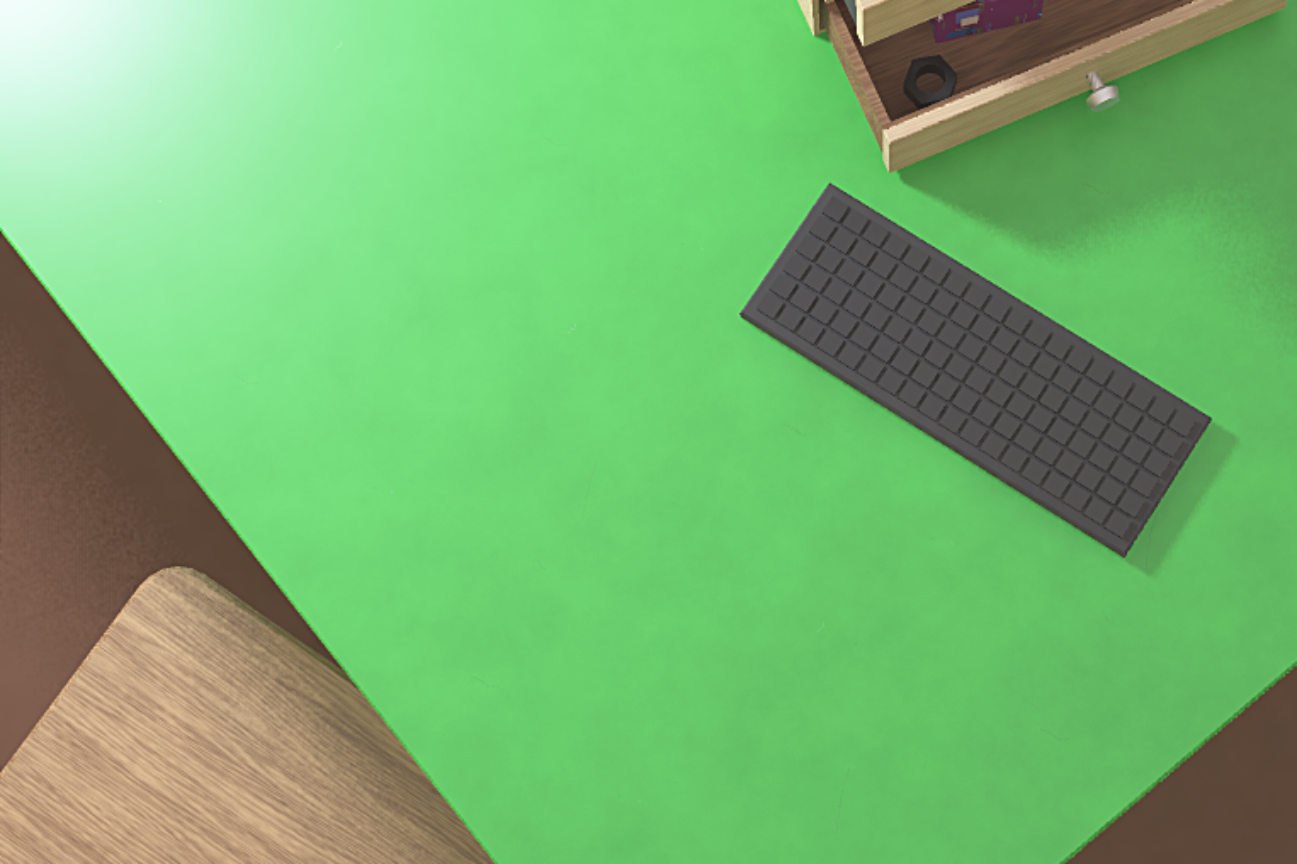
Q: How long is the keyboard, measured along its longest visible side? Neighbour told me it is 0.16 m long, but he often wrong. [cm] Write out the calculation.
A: Distance from the camera ~ 239.9 cm
Edges: (784, 248), (1166, 487)
Size in the image = sqrt((1166 - 784)**2 + (487 - 248)**2) = 451 px
Focal length ~ 3050 px
Real size = distance from the camera * size in the image / focal length = 239.9 * 451 / 3050 = 35.5 cm
